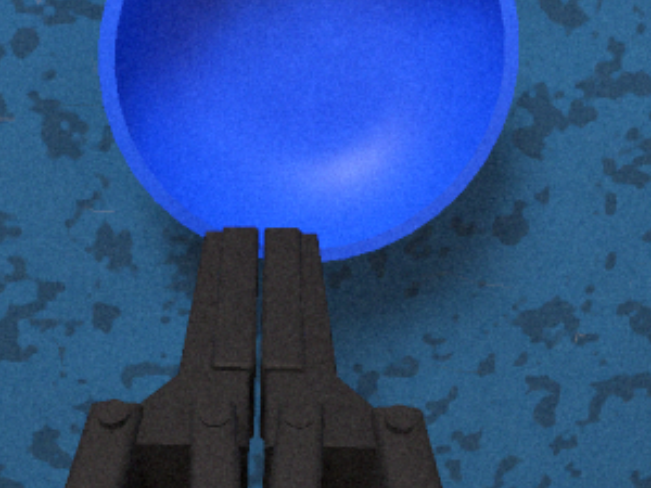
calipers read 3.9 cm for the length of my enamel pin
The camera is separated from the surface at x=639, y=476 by 26 cm.
